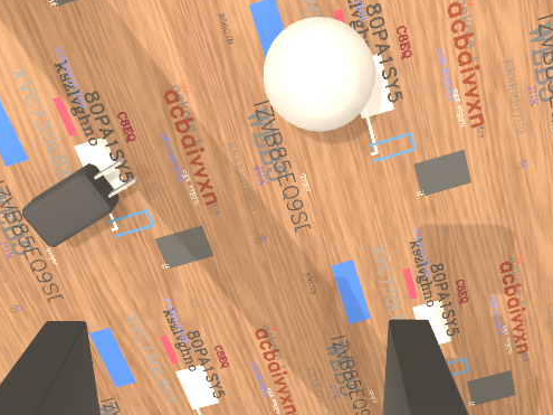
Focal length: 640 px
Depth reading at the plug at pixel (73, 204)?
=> 35.6 cm.
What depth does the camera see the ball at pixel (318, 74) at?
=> 29.6 cm.
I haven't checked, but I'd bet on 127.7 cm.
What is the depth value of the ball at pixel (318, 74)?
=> 29.6 cm.
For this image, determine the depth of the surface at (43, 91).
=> 35.8 cm.
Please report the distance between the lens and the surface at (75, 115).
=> 36.3 cm.
